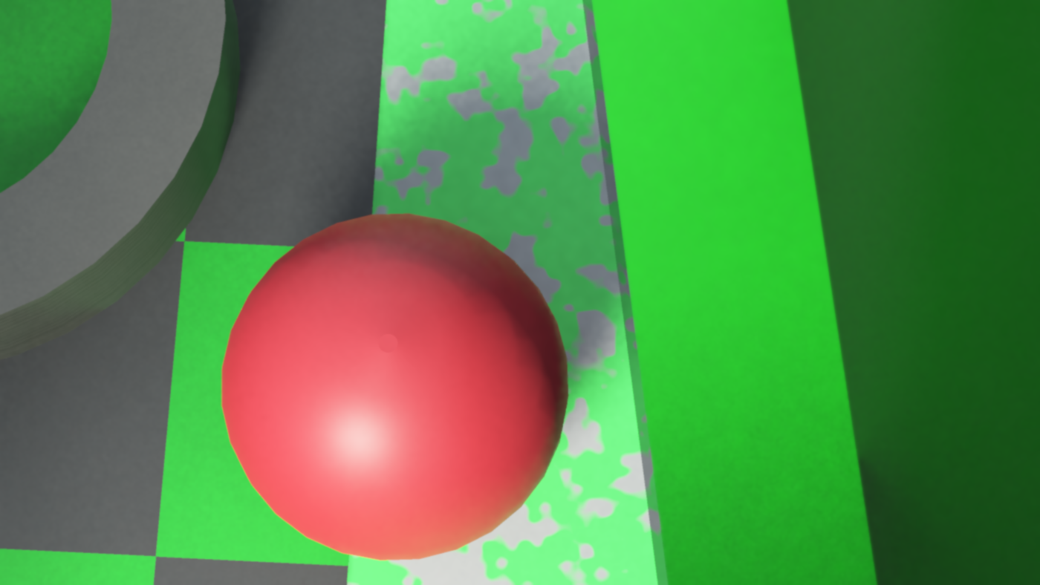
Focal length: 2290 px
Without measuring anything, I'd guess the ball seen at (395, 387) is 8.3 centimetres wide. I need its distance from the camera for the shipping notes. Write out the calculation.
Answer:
Real size ~ 5.5 cm
Opposite edges: (222, 387), (567, 387)
Size in the image = 567 - 222 = 345 px
Depth = focal length * real size / size in the image = 2290 * 5.5 / 345 = 36.5 cm
